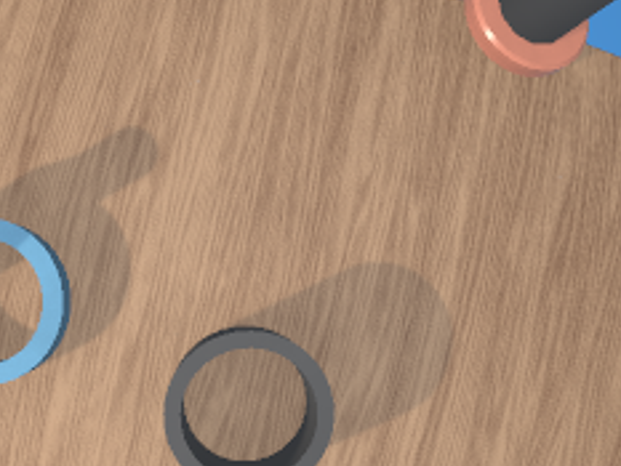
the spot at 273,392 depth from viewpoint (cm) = 41
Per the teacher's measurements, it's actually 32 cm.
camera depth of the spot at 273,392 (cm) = 32
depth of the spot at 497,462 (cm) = 33
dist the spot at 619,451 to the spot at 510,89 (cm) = 21
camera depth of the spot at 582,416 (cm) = 34
